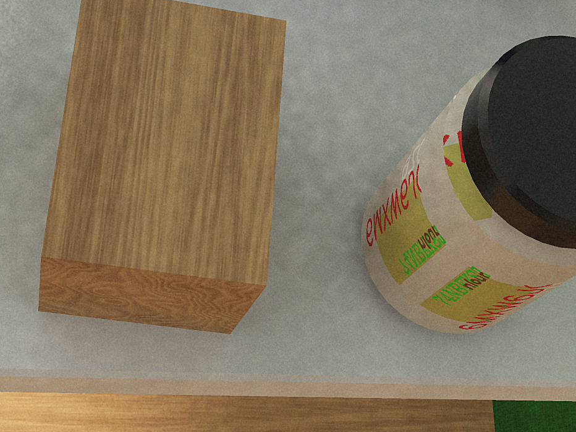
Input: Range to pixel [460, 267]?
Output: About 0.306 m from the camera.
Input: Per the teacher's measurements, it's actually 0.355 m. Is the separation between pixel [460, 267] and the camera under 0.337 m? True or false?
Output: false
